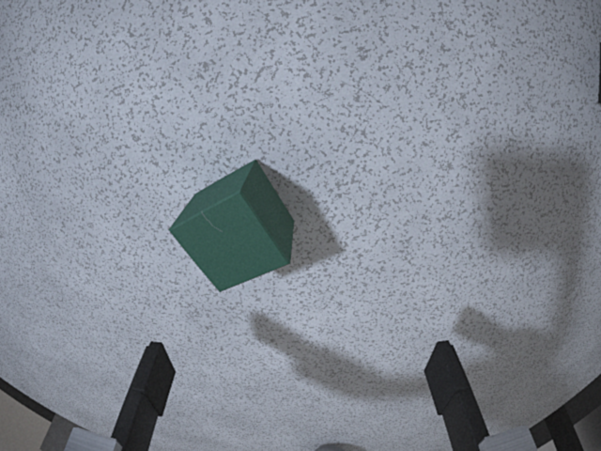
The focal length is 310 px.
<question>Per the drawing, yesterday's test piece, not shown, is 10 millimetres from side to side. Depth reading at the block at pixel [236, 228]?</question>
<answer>Roughly 93 millimetres</answer>
